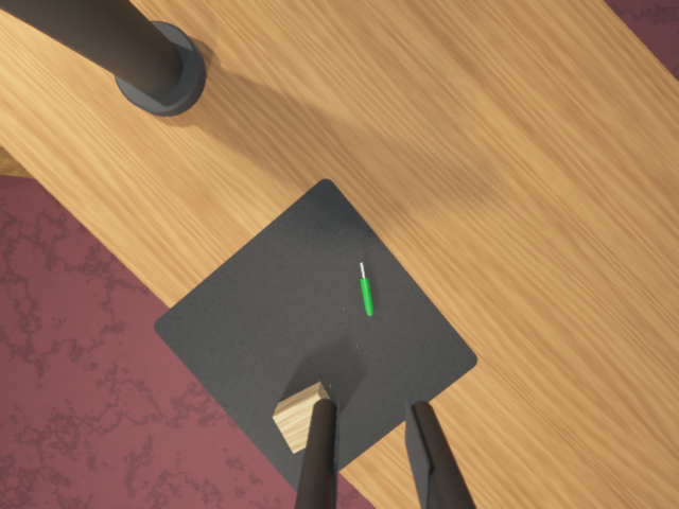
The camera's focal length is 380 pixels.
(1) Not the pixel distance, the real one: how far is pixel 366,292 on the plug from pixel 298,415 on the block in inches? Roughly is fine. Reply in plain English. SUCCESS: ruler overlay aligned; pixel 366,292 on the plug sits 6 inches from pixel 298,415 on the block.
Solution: Between pixel 366,292 on the plug and pixel 298,415 on the block, the distance is 6 inches.
